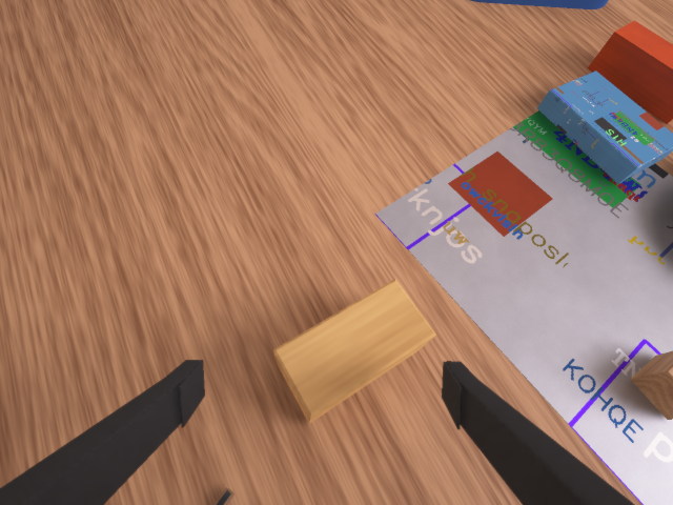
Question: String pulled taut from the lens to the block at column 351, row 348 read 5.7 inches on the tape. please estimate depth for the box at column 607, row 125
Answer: 9.4 inches

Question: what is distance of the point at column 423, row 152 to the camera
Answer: 9.4 inches

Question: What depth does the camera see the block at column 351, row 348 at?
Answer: 5.7 inches

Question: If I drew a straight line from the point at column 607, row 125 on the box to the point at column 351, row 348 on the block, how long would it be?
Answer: 8.8 inches

